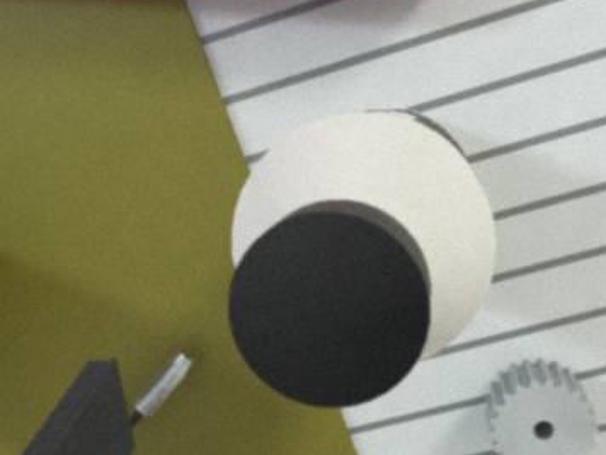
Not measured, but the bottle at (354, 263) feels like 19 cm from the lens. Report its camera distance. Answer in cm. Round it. 10
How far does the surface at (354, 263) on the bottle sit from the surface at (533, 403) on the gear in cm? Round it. 16
